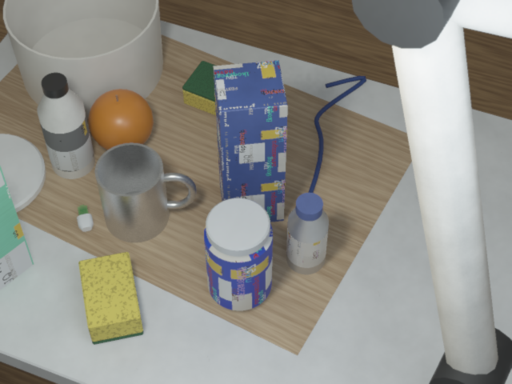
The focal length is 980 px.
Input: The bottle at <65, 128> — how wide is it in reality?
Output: 2.1in.
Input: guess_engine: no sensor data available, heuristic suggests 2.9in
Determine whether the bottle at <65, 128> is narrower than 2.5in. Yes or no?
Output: Yes.
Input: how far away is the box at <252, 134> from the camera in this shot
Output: 41.8in.
